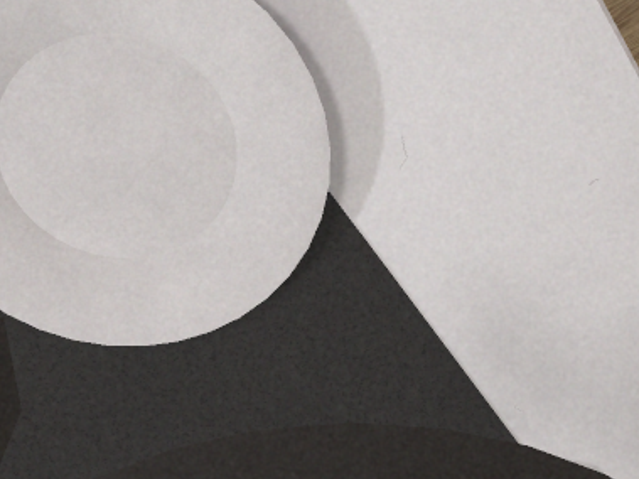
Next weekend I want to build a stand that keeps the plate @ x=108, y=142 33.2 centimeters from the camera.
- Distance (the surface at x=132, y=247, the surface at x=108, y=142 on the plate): 4.7 centimeters.
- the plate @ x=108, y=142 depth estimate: 40.1 centimeters.
